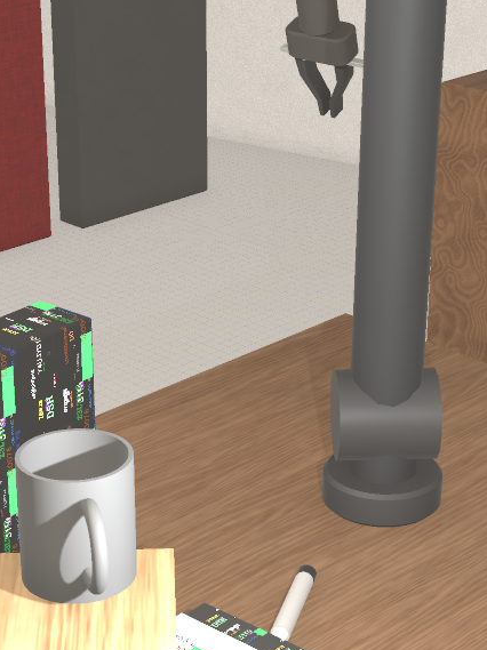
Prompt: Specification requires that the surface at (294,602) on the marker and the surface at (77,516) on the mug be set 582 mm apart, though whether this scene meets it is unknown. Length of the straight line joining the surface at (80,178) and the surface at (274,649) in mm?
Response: approximately 2965 mm

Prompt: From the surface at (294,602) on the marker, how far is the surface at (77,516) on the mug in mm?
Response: approximately 444 mm

